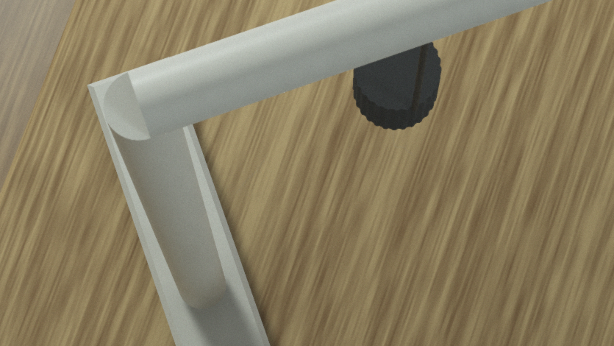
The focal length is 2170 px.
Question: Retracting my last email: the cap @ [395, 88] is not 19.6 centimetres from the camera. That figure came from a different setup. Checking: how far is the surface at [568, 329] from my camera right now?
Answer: 74.2 centimetres

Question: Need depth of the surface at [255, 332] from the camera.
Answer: 73 centimetres

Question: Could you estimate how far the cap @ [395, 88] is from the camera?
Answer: 58.8 centimetres

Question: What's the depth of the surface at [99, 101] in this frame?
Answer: 74.8 centimetres

